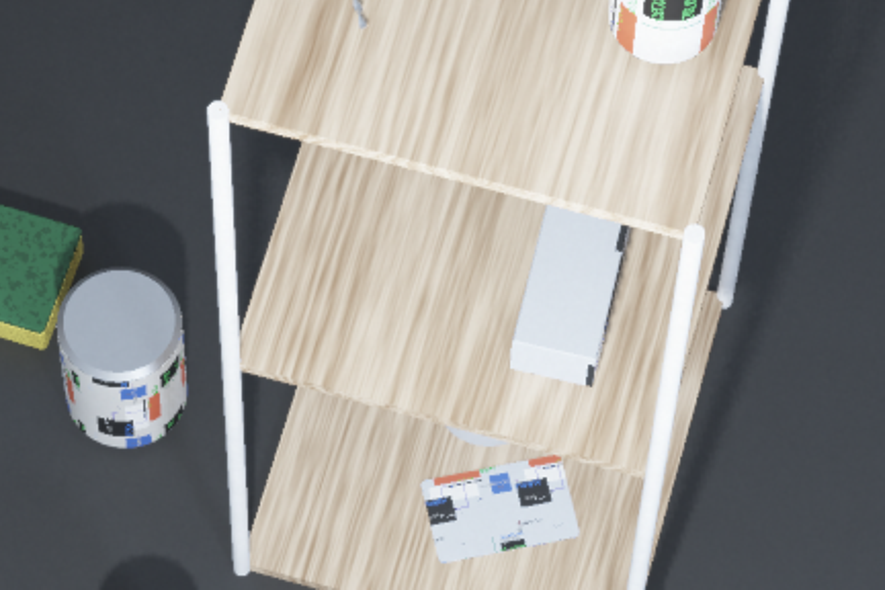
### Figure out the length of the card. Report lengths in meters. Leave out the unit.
0.08

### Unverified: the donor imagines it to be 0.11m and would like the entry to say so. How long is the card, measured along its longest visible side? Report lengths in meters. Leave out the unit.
0.08

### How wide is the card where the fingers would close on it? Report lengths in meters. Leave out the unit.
0.05

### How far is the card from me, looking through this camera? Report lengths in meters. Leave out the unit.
2.73

